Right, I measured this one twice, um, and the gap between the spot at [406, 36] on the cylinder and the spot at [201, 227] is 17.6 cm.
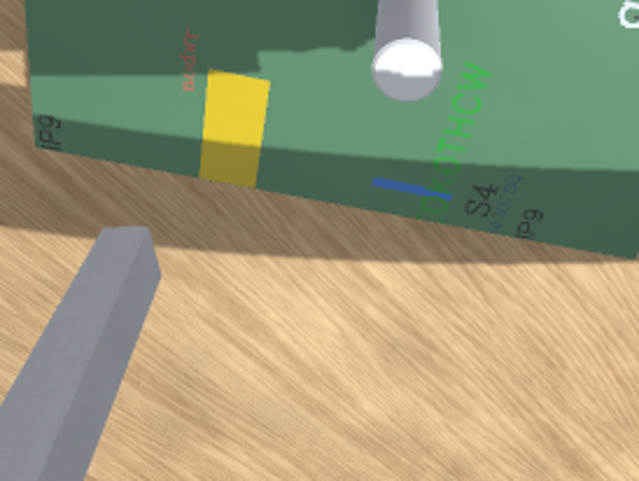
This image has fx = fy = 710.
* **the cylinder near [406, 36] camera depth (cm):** 17.8
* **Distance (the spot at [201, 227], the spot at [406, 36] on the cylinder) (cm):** 17.6
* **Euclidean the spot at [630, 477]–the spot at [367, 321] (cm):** 20.5
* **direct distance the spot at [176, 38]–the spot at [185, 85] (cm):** 1.8
